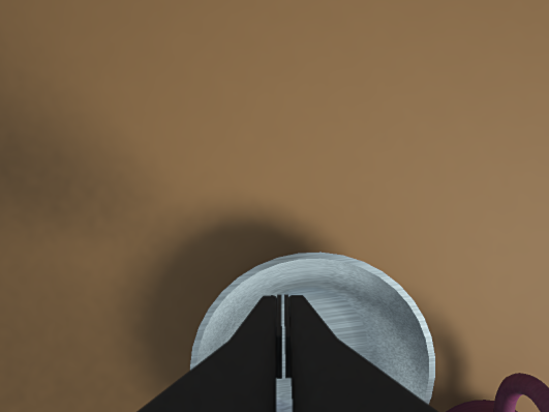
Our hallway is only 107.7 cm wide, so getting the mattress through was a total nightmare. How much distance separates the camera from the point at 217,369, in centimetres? Approximately 8.6 cm.
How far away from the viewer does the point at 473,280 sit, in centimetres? Approximately 22.6 cm.
